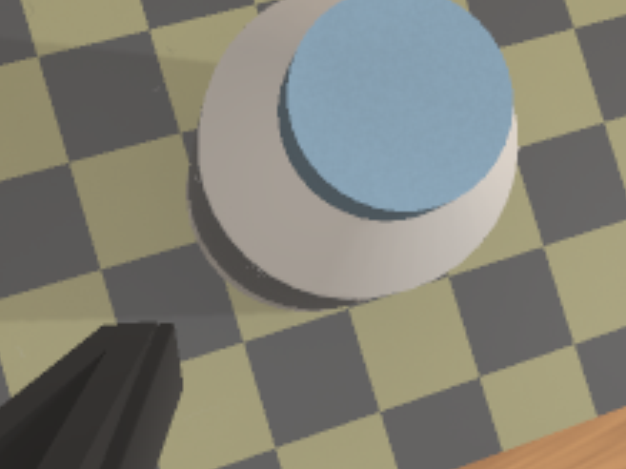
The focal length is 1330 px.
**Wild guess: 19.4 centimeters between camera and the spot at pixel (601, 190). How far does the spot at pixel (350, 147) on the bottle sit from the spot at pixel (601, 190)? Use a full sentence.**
The spot at pixel (350, 147) on the bottle and the spot at pixel (601, 190) are 12.6 centimeters apart.

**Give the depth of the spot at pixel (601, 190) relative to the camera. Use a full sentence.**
The spot at pixel (601, 190) is at a depth of 28.5 centimeters.

